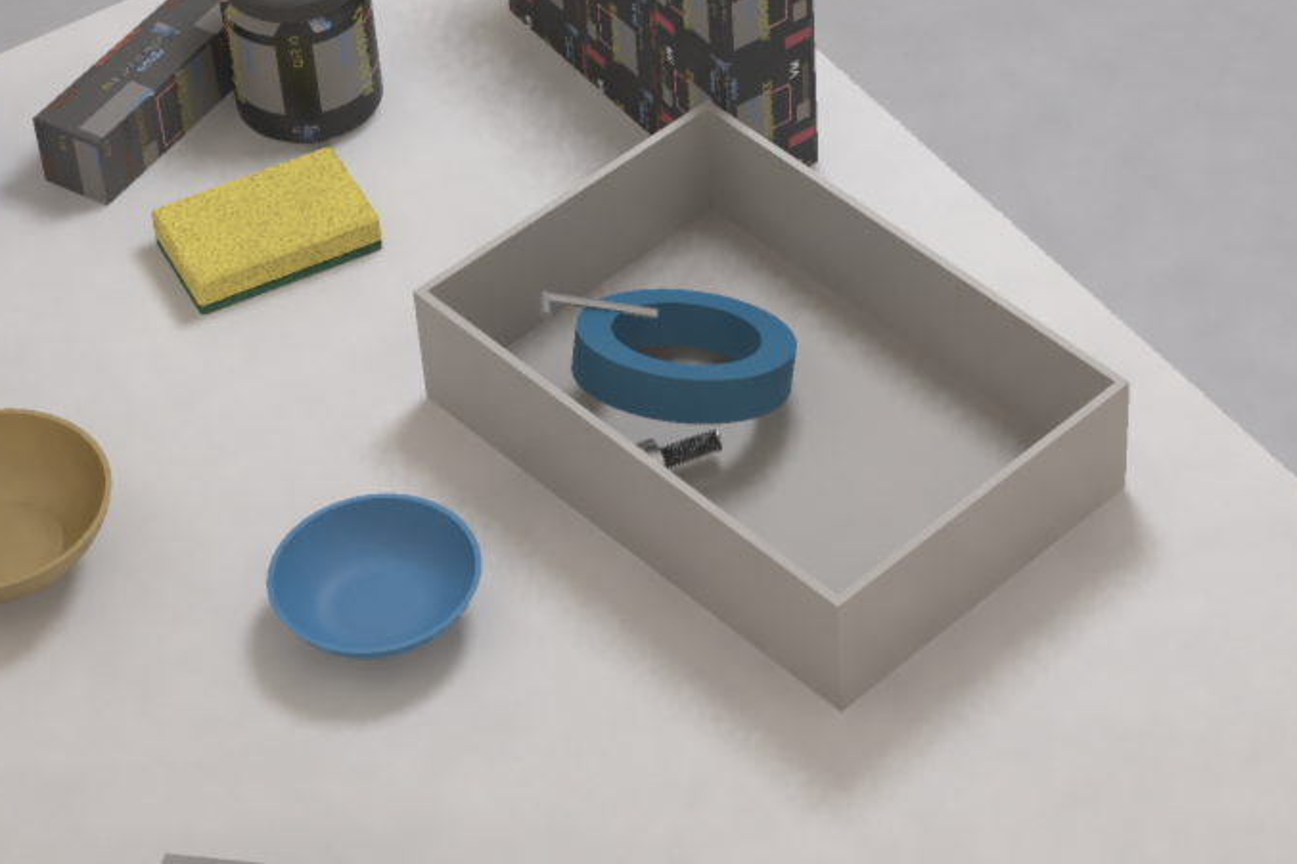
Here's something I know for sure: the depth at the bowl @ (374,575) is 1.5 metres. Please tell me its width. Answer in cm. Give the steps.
Depth ≈ 150.0 cm (as stated)
Edge pixels: (270, 602), (480, 549)
Span in pixels = √((480 − 270)² + (602 − 549)²) = 217 px
Focal length ≈ 3850 px
Real span = depth × span in pixels / focal length = 150.0 × 217 / 3850 = 8.5 cm
